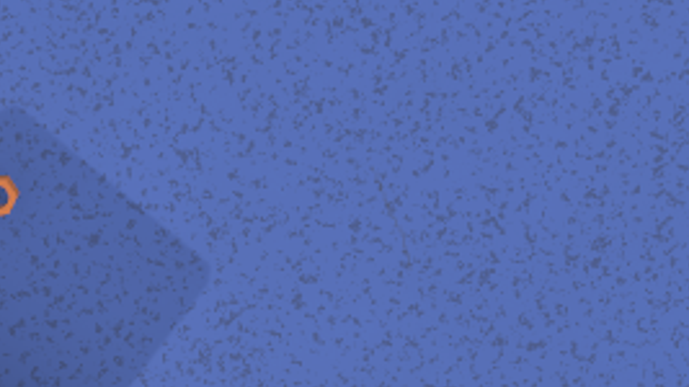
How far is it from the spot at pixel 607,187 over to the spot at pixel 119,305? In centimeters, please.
13.6cm
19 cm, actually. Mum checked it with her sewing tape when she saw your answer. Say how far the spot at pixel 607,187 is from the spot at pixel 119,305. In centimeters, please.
19cm
